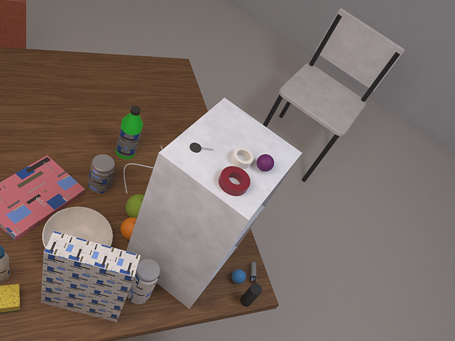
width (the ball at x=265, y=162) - 0.039 m.
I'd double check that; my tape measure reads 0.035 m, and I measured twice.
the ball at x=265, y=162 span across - 0.035 m.
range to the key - 0.941 m.
